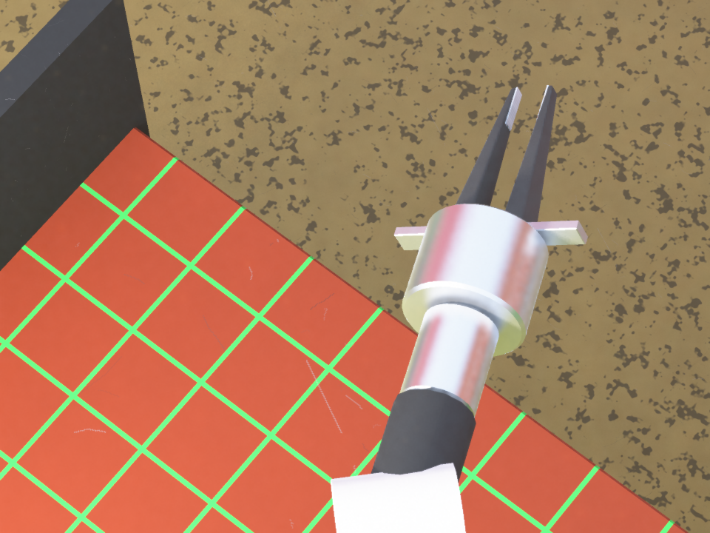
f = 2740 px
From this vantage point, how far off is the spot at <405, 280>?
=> 2.5 metres.
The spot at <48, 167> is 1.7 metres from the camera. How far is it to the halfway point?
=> 0.85 metres.
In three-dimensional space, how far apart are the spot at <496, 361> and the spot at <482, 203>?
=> 0.98 metres.
